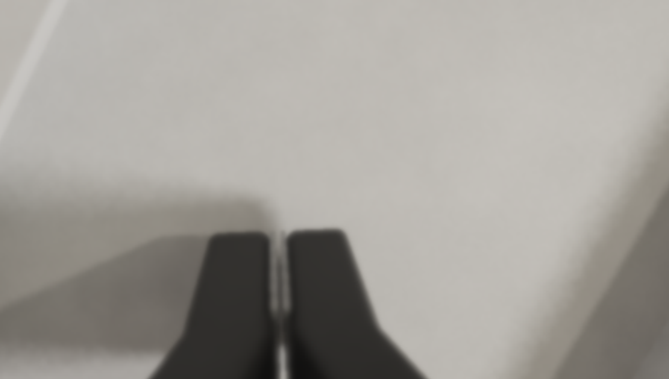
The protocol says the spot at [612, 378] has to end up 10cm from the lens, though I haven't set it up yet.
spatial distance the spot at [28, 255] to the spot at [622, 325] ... 9cm
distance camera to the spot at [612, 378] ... 14cm
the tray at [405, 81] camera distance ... 12cm
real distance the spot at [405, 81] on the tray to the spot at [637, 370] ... 6cm
